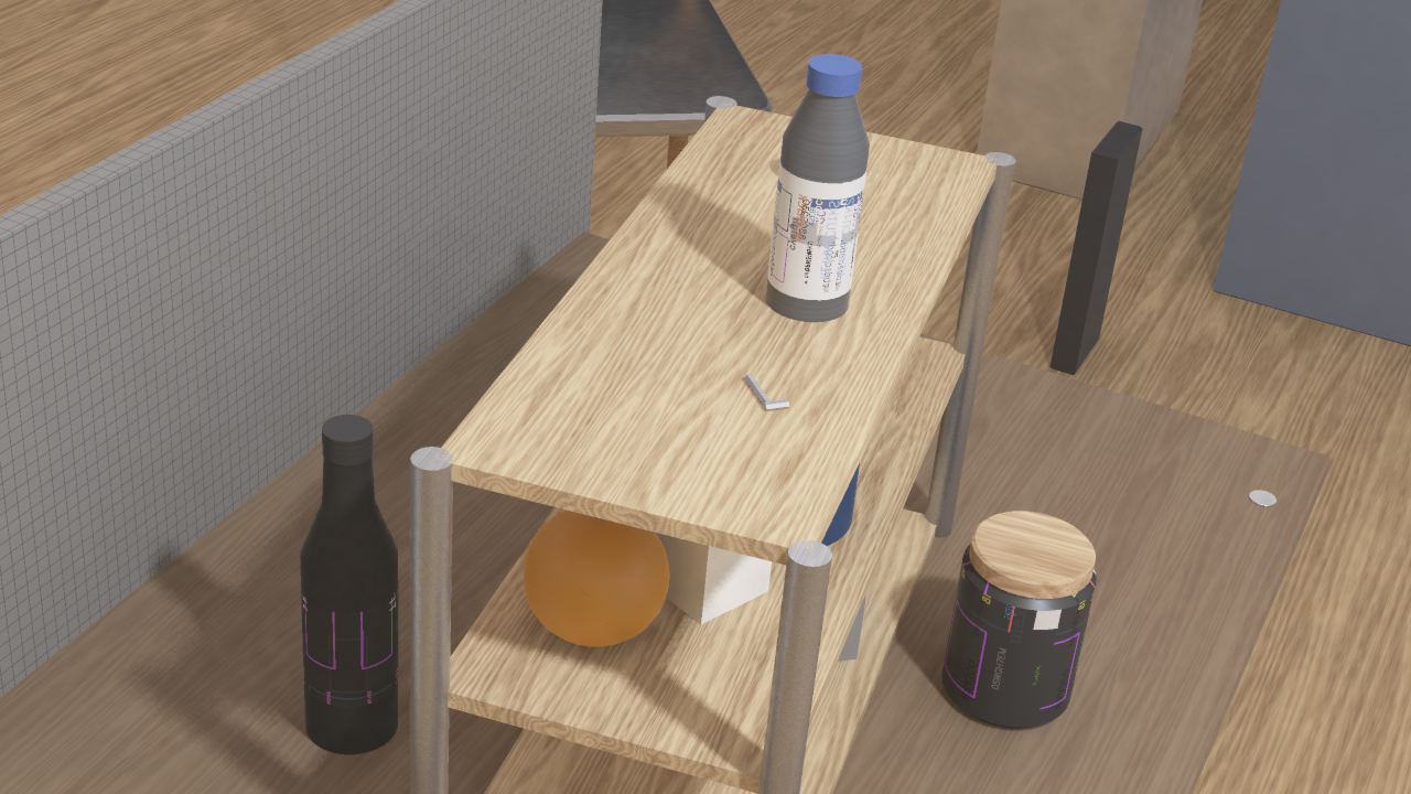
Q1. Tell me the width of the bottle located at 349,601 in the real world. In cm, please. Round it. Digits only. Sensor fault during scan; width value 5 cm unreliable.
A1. 6

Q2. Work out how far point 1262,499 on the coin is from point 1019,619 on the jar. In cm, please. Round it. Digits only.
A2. 40

